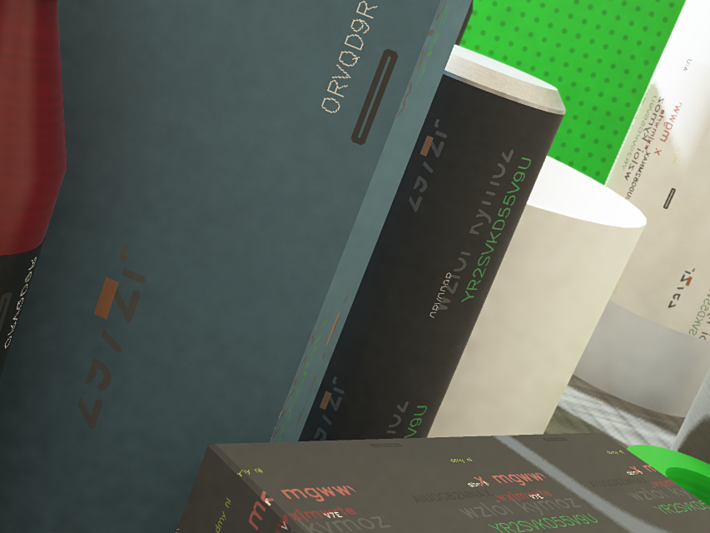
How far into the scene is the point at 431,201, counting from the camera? 0.292 meters
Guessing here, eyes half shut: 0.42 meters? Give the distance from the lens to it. 0.292 meters
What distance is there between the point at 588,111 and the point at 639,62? 0.159 meters
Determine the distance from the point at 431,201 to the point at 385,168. 0.057 meters
